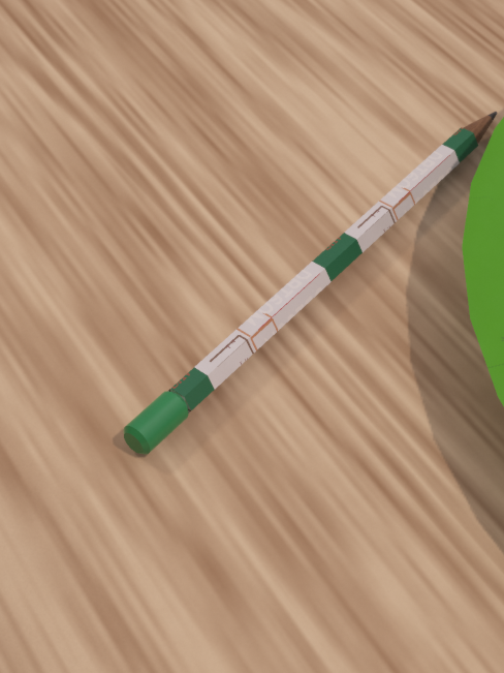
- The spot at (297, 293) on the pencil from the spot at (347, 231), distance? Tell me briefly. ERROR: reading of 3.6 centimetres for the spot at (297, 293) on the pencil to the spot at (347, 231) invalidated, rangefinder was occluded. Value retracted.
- Close to 2.3 centimetres.
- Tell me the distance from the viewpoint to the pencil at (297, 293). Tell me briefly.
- Looks like 29.8 centimetres.
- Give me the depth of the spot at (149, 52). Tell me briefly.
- Close to 37 centimetres.
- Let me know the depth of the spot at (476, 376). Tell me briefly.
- Looks like 29 centimetres.
